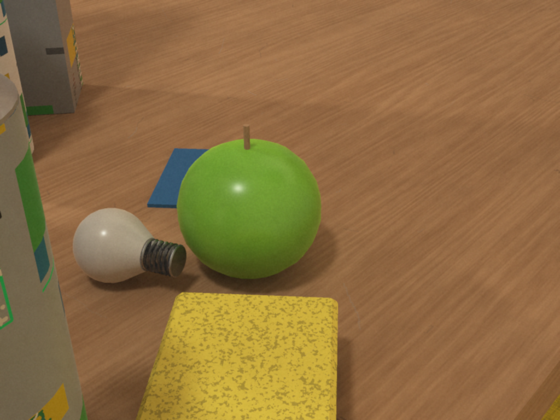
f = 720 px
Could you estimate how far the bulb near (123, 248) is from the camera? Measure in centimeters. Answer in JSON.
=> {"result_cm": 29}
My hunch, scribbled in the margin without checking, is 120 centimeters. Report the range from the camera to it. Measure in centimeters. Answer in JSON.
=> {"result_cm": 29}
